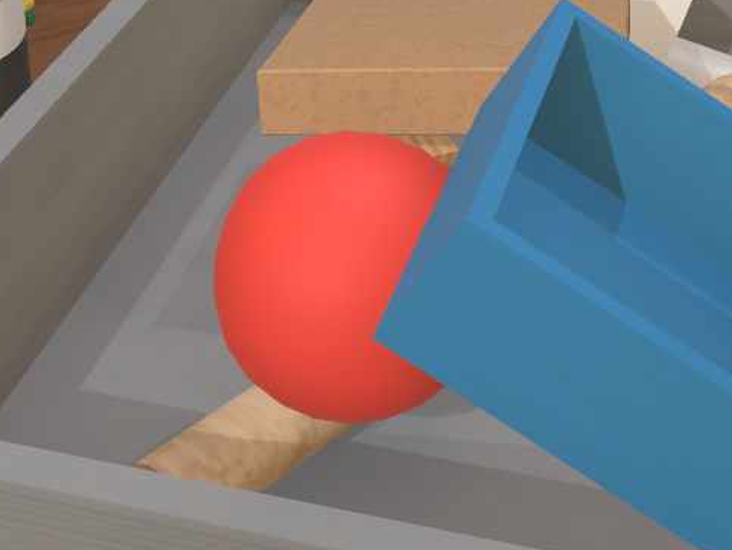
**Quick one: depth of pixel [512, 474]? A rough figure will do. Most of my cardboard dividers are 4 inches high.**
17 inches

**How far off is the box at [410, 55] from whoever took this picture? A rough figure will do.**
18 inches

